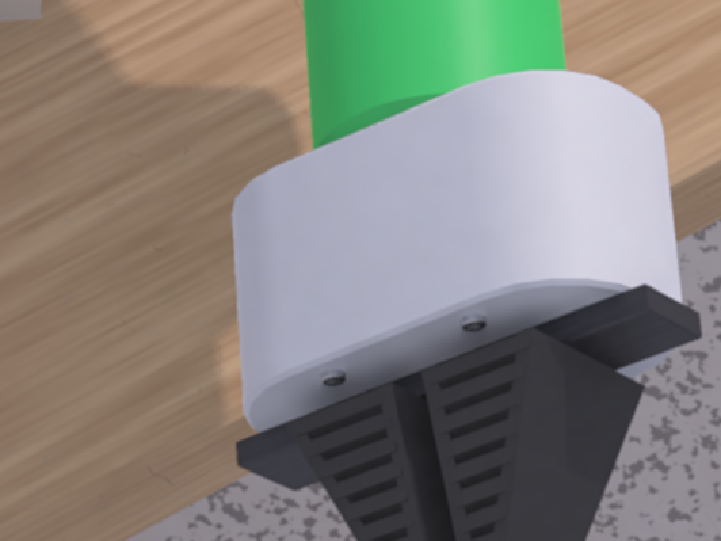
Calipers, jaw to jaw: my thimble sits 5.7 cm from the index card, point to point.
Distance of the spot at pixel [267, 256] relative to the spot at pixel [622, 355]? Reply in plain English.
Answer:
Straight-line distance, the spot at pixel [622, 355] to the spot at pixel [267, 256]: 7.5 cm.
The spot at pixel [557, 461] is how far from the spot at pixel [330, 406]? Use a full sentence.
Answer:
Measured in 3D, the distance from the spot at pixel [330, 406] to the spot at pixel [557, 461] is 5.4 cm.
